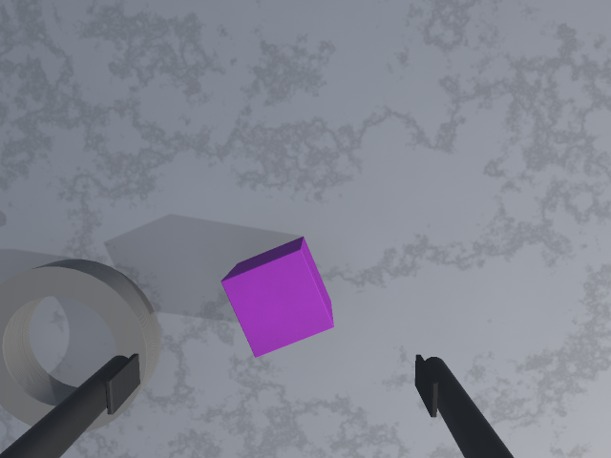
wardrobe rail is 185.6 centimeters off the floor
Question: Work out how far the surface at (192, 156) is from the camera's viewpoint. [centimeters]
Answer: Approximately 26.2 centimeters

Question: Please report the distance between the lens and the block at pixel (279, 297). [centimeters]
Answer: Approximately 22.2 centimeters

